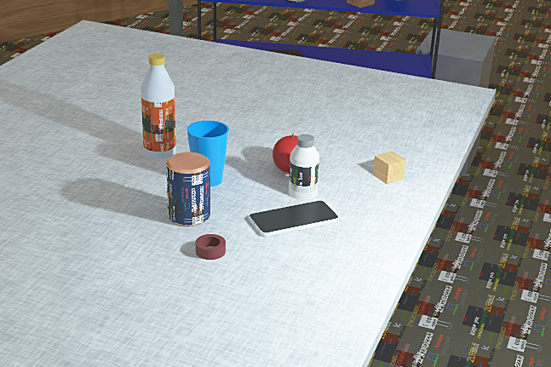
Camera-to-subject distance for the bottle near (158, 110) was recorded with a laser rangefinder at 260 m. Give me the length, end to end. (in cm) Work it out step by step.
260 m can't be right, so I'll go by the picture.
Depth ≈ 178.7 cm
Endpoints: (156, 53), (159, 157)
Apparent size = sqrt((159 - 156)^2 + (157 - 53)^2) = 104 px
Focal length ≈ 940 px
Real size = depth * apparent size / focal length = 178.7 * 104 / 940 = 19.8 cm
